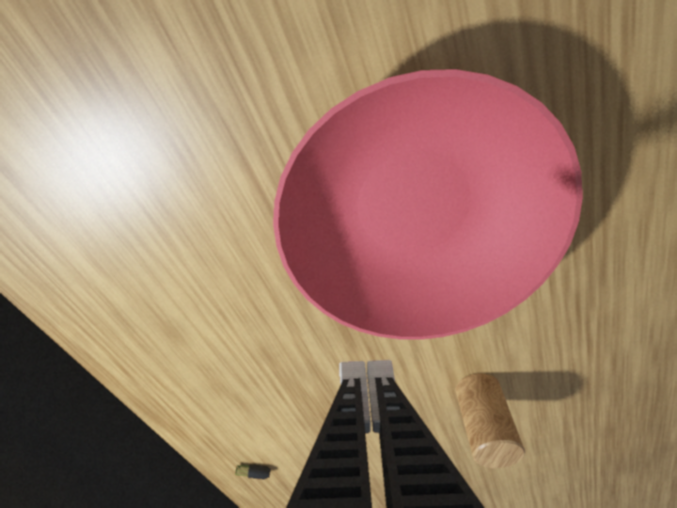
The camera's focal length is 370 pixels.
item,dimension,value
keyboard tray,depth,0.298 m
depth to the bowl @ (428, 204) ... 0.251 m.
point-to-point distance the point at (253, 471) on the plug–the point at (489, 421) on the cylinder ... 0.29 m.
